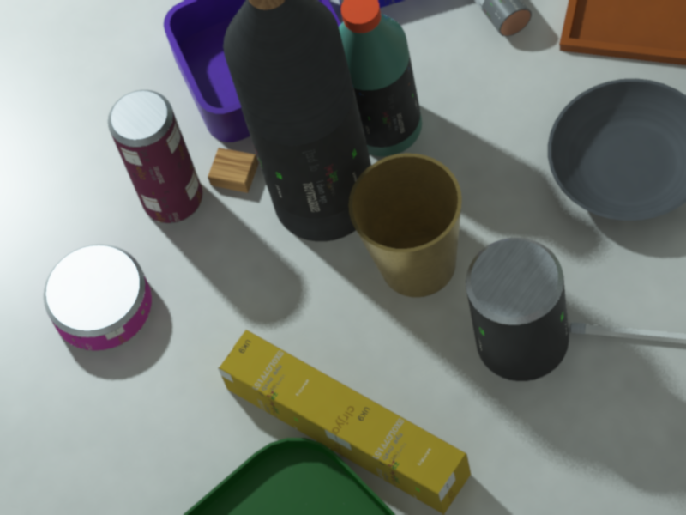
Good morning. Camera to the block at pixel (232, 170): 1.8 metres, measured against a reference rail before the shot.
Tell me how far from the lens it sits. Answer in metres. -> 1.8
